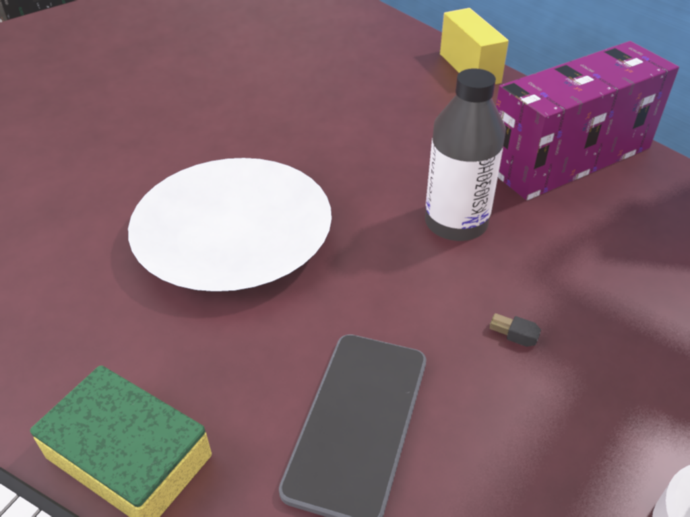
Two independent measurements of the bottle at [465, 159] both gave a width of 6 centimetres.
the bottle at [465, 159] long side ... 16 centimetres
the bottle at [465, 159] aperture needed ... 6 centimetres
